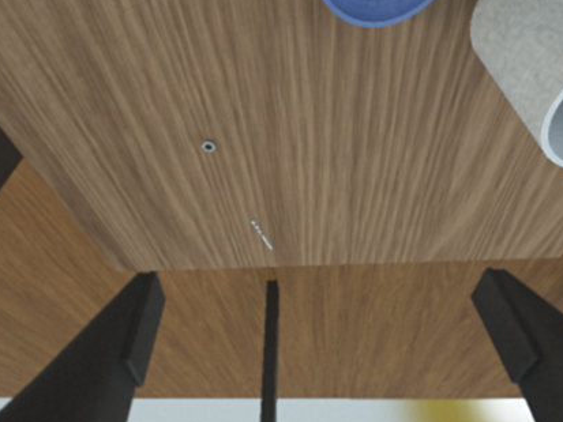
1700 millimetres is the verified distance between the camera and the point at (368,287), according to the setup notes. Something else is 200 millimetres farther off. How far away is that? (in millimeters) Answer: 1900 millimetres
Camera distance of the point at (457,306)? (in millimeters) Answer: about 1822 millimetres
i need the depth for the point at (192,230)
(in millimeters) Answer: about 309 millimetres
